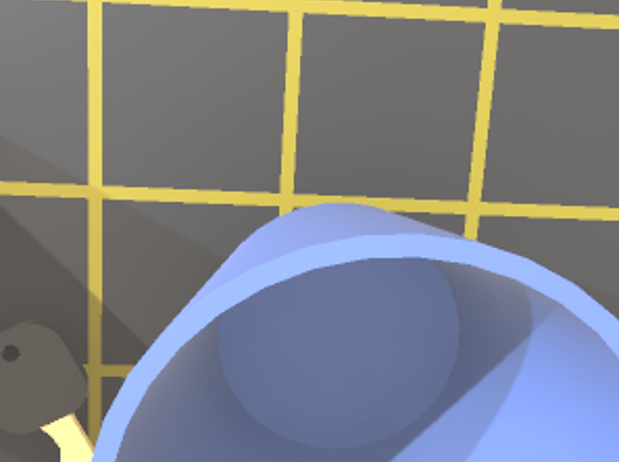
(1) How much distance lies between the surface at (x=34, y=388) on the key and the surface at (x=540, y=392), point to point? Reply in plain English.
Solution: About 10.5 cm apart.
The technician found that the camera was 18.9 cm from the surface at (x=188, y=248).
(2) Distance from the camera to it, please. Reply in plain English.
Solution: According to the information above, 18.9 cm.
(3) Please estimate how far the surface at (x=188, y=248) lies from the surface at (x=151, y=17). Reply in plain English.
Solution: I get 4.8 cm.
